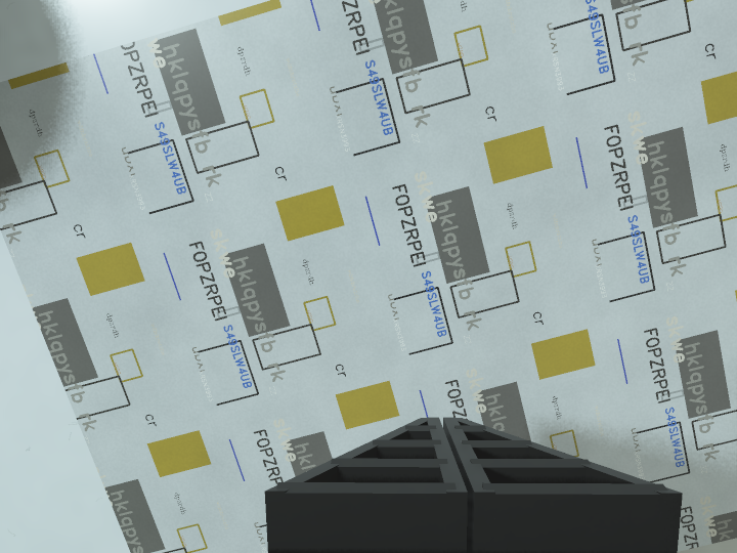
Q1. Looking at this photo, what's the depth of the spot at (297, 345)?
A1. 207 mm.

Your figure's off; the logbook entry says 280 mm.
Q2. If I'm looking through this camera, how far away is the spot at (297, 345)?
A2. 280 mm.

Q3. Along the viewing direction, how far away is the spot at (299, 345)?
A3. 280 mm.

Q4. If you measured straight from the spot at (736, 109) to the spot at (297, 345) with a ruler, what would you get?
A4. 206 mm.

